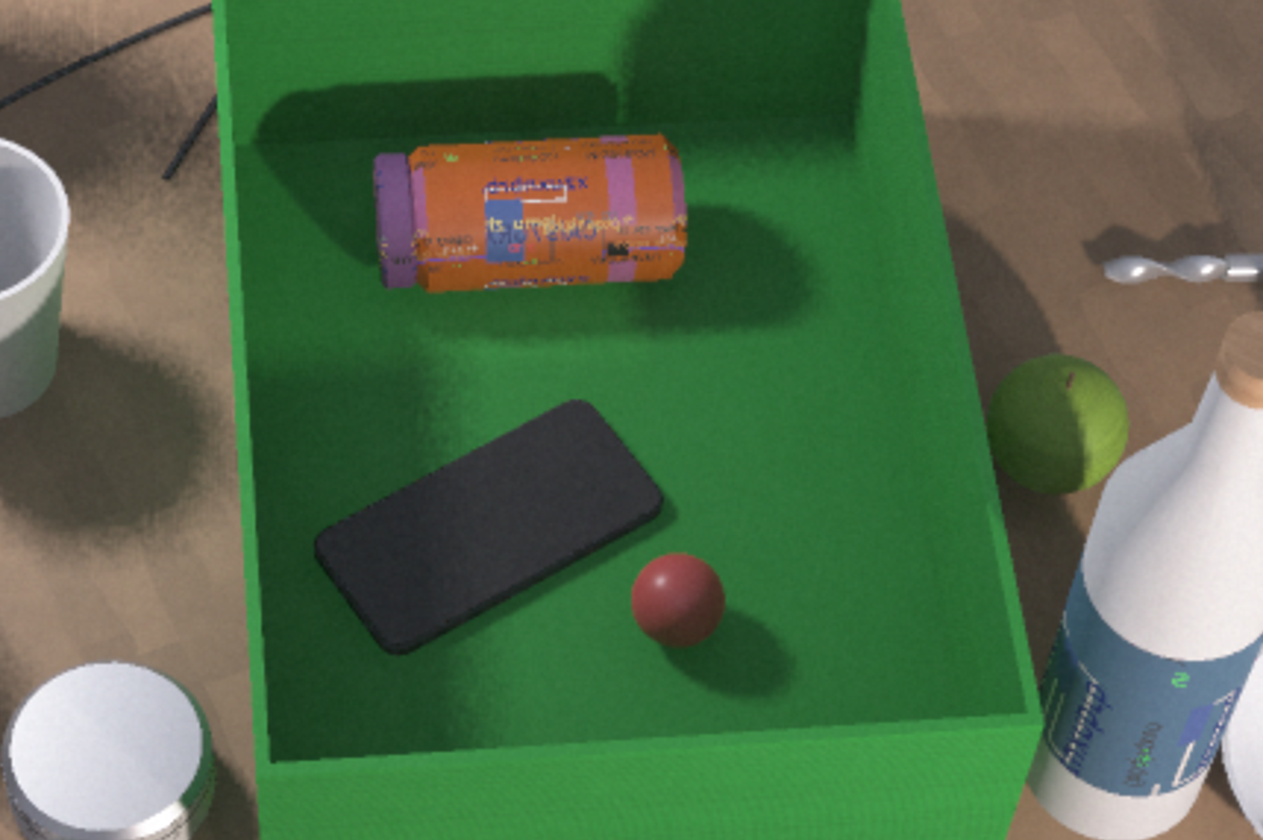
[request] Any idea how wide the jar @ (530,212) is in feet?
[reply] About 0.2 feet
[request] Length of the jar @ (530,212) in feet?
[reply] About 0.4 feet
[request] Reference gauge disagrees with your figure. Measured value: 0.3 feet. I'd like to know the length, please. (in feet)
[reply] 0.3 feet
